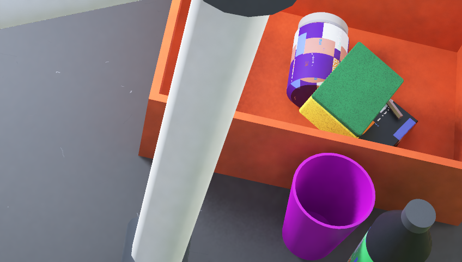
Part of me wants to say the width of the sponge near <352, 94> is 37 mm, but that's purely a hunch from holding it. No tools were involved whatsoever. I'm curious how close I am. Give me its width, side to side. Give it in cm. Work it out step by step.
Distance ≈ 108.0 cm
Endpoints: (328, 76), (375, 116)
Size in the image = sqrt((375 - 328)^2 + (116 - 76)^2) = 62 px
Focal length ≈ 980 px
True size = distance * size in the image / focal length = 108.0 * 62 / 980 = 6.8 cm
